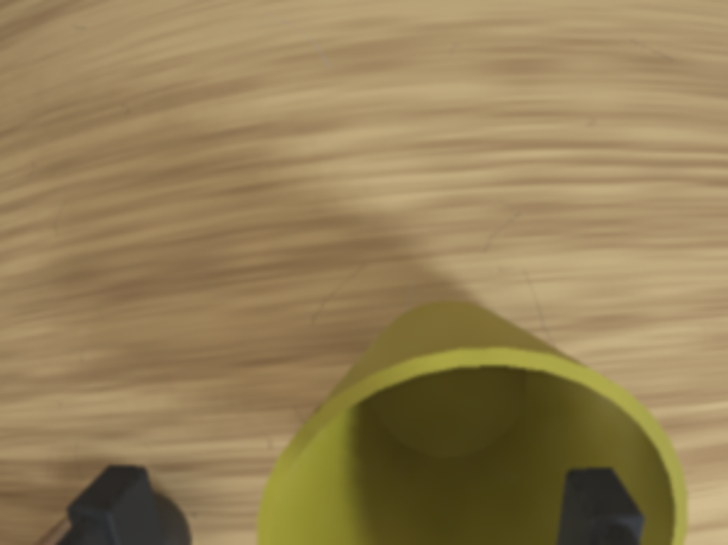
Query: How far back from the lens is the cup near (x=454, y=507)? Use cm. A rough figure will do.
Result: about 18 cm
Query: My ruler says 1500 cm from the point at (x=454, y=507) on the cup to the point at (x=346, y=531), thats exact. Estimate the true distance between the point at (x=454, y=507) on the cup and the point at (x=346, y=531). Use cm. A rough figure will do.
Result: 1500 cm can't be right. It looks like about 5 cm.
